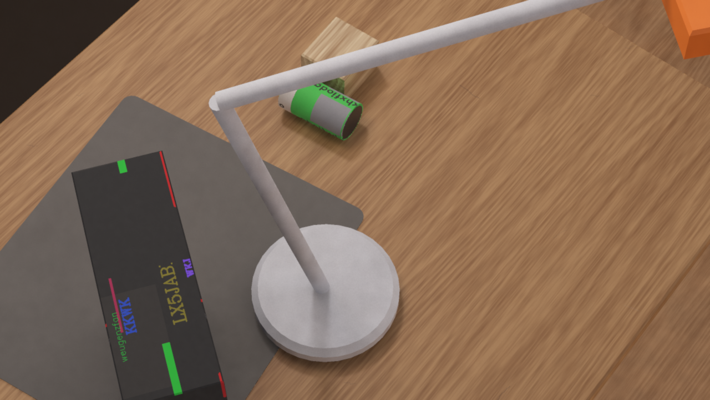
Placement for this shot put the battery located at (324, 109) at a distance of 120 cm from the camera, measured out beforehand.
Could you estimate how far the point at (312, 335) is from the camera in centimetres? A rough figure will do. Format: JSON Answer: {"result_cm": 110}
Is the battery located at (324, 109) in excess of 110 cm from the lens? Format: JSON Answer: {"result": true}
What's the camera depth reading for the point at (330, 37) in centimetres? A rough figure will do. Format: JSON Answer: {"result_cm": 123}
